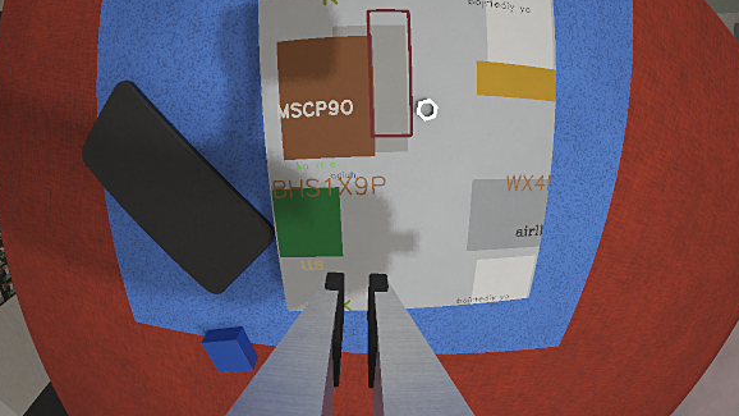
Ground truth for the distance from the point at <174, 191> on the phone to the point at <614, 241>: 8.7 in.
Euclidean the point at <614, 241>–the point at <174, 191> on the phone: 8.7 in
